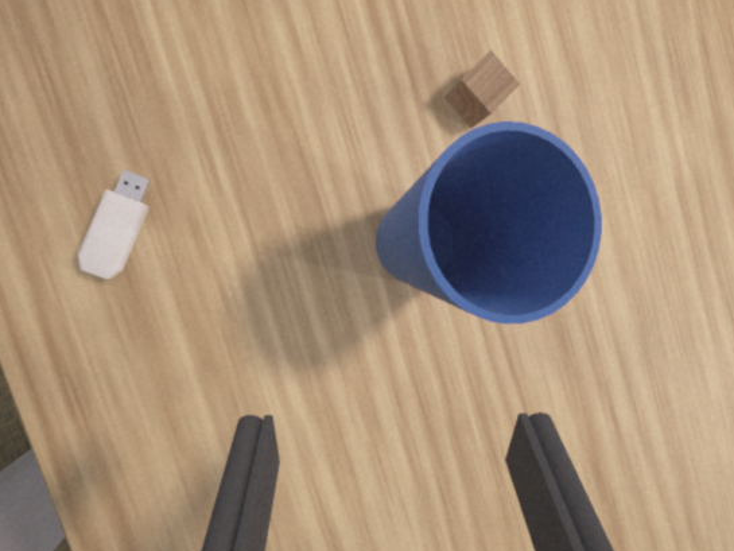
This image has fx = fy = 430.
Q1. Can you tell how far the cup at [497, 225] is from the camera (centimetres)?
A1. 20.4

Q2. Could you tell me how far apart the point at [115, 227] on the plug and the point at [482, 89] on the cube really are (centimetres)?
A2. 19.5

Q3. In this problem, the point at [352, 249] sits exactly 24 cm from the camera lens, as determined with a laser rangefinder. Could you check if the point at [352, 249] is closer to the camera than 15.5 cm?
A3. No

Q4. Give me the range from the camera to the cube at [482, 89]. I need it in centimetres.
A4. 22.9

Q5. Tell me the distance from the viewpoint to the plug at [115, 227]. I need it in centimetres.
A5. 20.6

